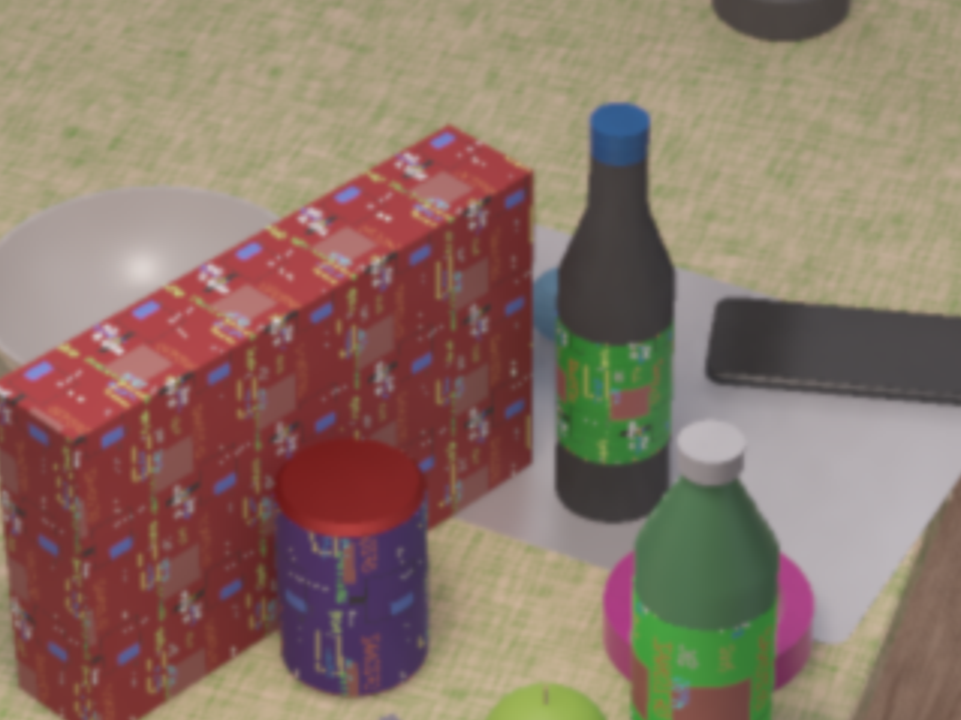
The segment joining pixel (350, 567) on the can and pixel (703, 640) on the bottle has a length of 0.19 metres.
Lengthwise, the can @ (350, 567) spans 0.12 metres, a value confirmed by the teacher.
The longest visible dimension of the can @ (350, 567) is 0.12 metres.
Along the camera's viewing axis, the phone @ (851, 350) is 2.03 metres out.
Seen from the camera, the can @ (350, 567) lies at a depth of 1.78 metres.
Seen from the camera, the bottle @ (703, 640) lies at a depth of 1.69 metres.
